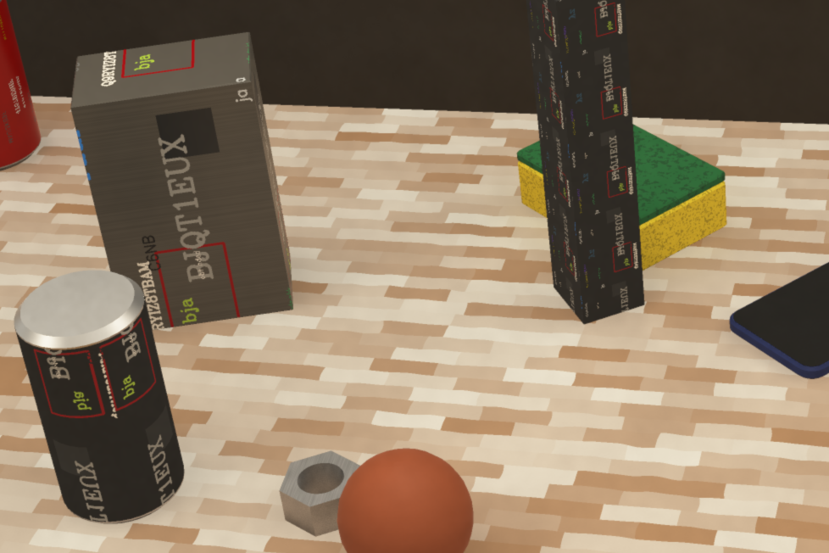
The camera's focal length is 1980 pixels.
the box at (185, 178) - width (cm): 10.5
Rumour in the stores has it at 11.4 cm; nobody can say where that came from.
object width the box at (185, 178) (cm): 10.5
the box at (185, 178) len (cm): 16.7
